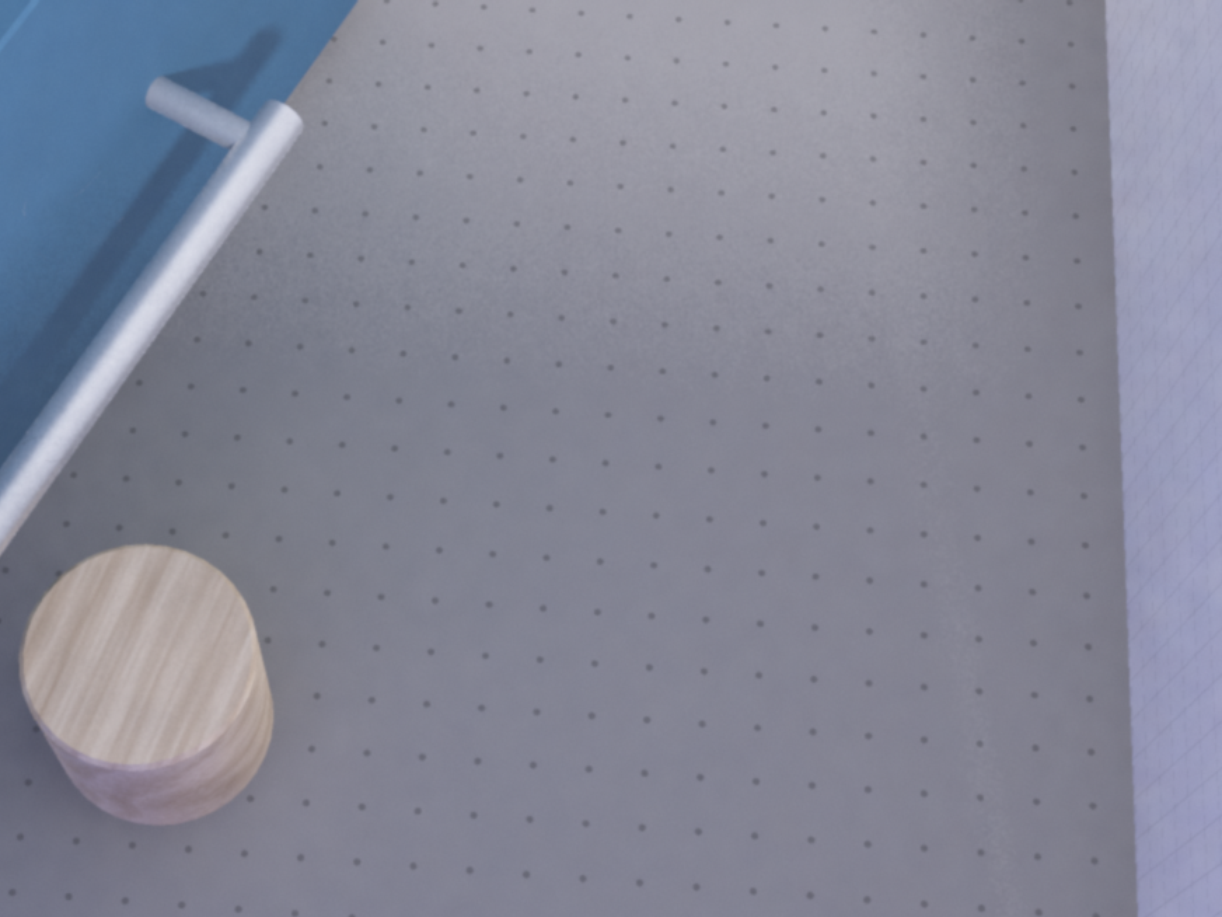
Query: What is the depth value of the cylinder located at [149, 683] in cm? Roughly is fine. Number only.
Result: 51
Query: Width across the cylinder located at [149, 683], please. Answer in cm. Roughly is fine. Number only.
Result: 5
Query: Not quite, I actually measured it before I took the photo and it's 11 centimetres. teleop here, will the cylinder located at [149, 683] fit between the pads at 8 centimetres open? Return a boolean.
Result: false
